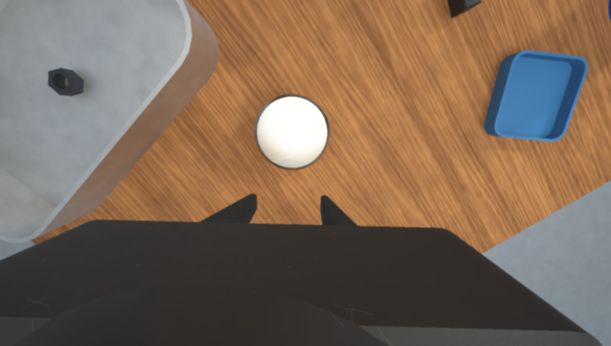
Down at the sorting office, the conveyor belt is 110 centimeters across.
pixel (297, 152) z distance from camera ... 26.1 centimeters.
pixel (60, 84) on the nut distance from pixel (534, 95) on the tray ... 55.9 centimeters.
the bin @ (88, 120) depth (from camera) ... 27.9 centimeters.
